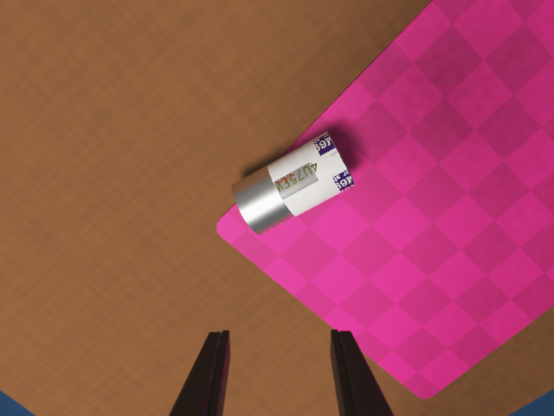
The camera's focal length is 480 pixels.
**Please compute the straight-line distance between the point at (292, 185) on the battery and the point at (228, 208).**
0.057 m

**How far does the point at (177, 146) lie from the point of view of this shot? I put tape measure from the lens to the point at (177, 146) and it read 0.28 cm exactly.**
Roughly 0.28 m. The 0.28 cm figure must have the wrong number or unit.

